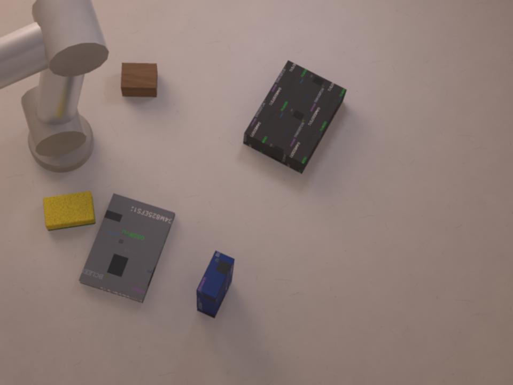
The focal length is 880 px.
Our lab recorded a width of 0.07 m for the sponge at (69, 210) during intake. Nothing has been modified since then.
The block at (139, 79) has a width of 0.08 m.
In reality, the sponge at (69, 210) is 0.07 m wide.
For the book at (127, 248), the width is 0.14 m.
